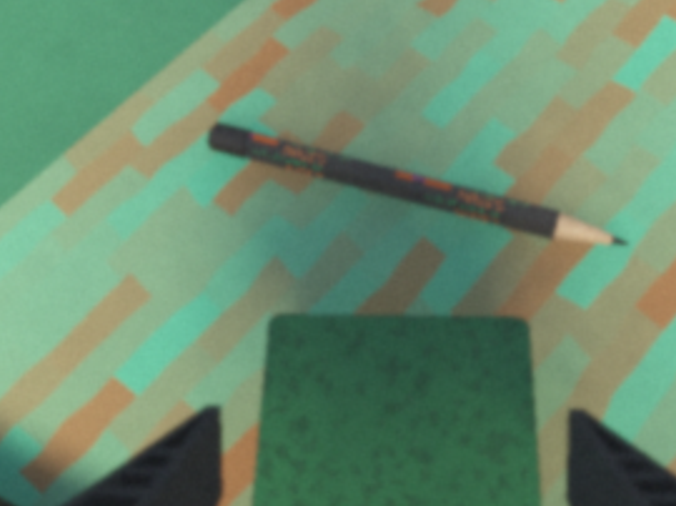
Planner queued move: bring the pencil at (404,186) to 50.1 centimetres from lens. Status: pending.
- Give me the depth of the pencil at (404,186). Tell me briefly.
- Maybe 21.2 centimetres.
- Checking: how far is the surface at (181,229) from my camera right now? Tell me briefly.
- Somewhere near 22.7 centimetres.
